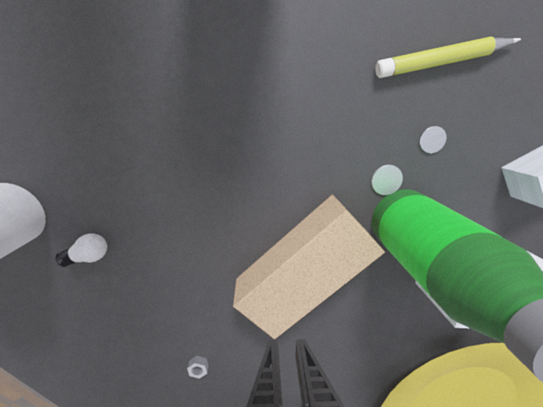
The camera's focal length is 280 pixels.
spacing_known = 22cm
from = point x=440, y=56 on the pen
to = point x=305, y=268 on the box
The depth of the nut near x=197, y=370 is 36cm.
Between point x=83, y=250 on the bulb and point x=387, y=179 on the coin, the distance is 31cm.
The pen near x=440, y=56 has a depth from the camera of 24cm.
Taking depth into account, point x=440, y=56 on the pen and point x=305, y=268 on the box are 22cm apart.
